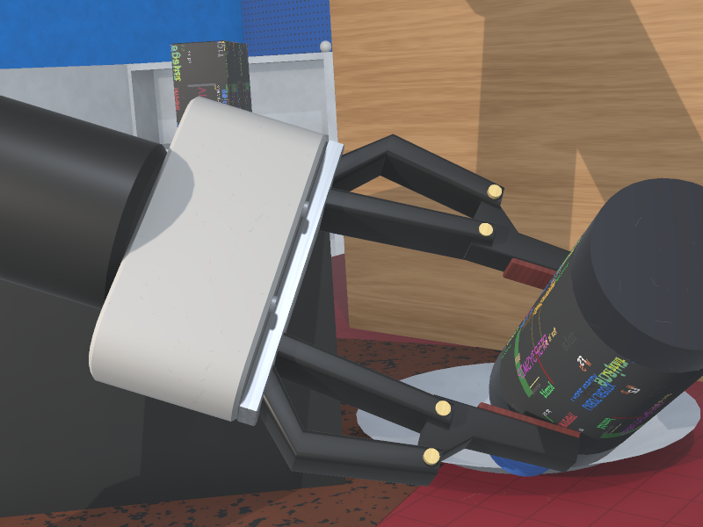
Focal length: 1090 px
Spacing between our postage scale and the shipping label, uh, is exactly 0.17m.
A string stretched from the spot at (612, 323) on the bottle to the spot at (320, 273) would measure 0.47m.
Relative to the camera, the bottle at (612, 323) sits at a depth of 0.27m.
